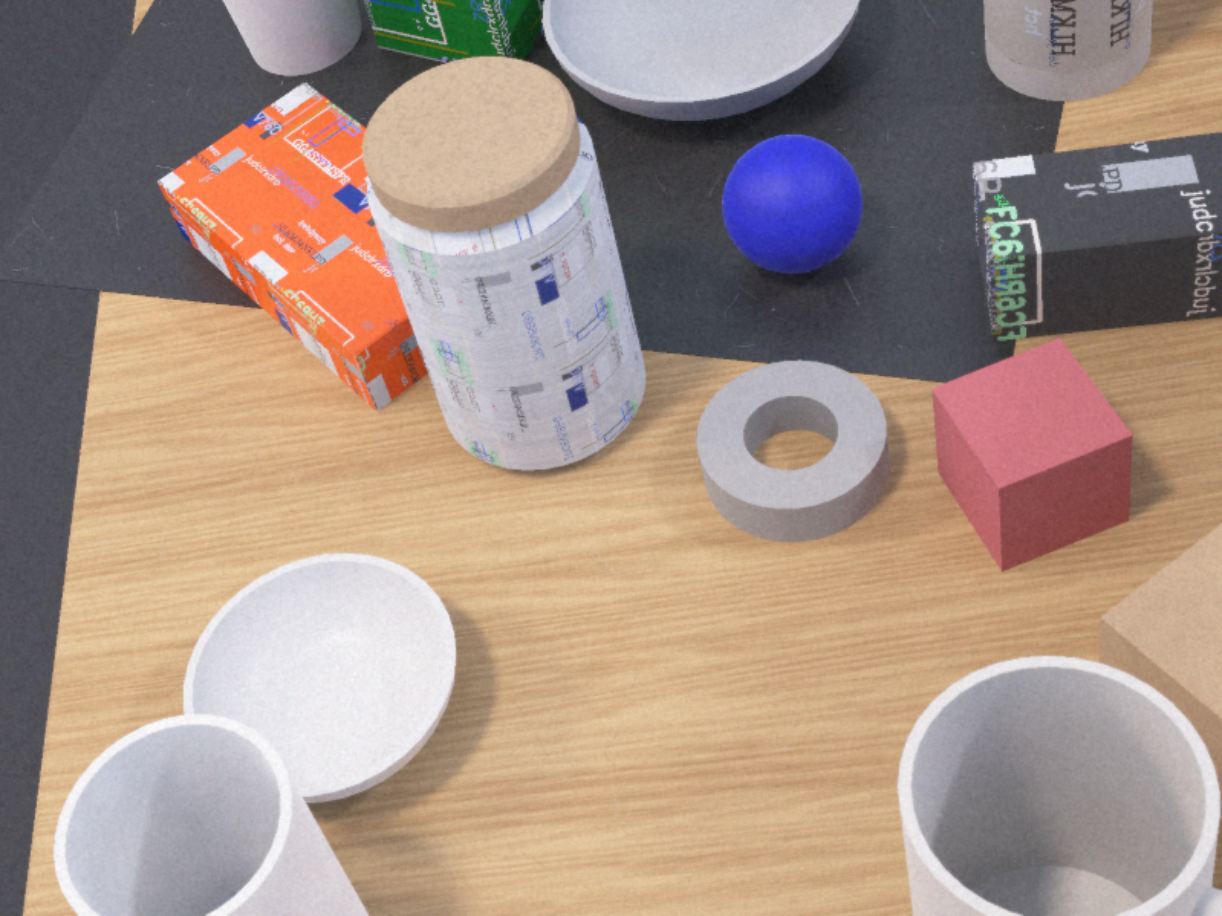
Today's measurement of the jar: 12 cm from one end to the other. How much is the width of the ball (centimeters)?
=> 4
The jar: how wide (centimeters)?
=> 5.8
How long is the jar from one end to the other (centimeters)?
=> 12
